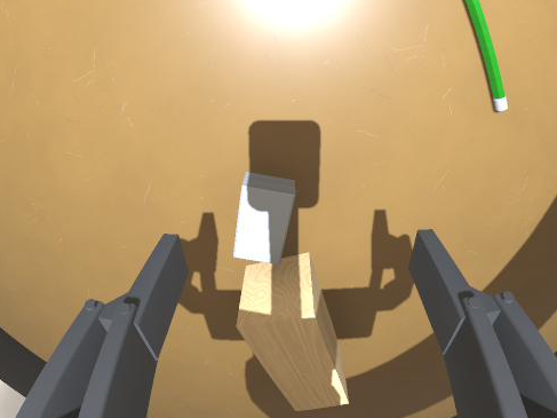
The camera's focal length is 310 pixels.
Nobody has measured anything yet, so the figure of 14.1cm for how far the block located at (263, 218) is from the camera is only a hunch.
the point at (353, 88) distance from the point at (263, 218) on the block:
10.4cm
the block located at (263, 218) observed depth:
20.9cm
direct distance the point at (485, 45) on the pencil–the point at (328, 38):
10.7cm
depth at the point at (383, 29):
16.6cm
